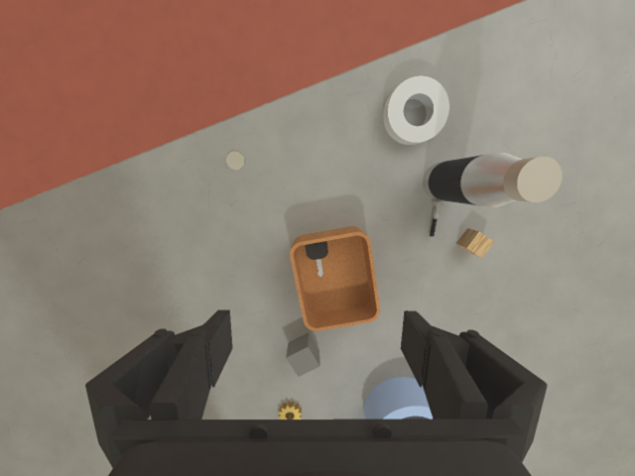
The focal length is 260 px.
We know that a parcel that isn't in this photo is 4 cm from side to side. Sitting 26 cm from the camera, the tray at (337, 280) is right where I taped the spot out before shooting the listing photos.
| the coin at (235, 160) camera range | 24 cm. |
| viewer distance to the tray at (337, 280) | 26 cm. |
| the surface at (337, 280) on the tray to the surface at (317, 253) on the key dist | 3 cm. |
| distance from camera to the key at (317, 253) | 25 cm. |
